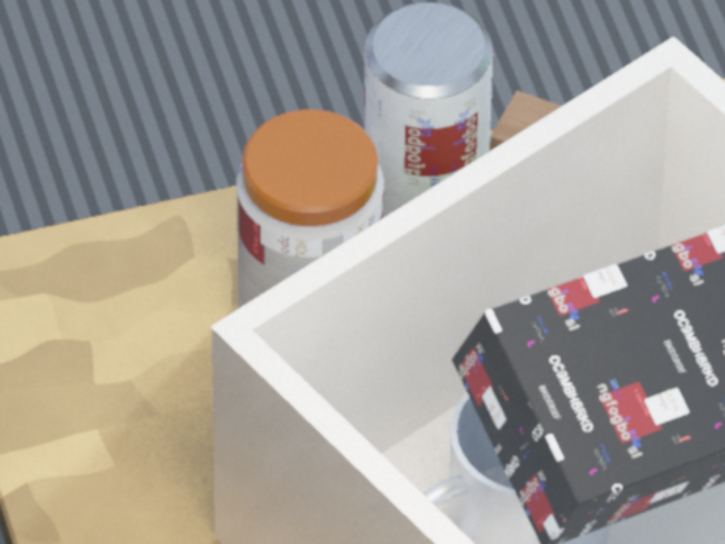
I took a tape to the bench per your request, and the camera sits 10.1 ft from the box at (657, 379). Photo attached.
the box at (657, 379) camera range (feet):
10.1
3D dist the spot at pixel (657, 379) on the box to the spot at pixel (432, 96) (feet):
0.8
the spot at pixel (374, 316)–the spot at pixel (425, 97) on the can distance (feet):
0.5
